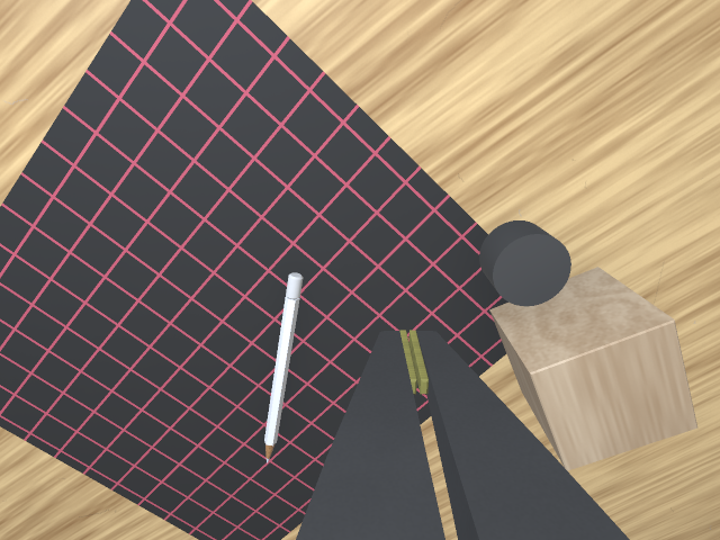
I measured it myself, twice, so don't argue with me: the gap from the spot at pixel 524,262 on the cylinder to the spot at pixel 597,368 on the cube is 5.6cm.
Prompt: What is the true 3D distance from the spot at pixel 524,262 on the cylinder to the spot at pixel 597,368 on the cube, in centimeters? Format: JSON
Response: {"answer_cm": 5.6}

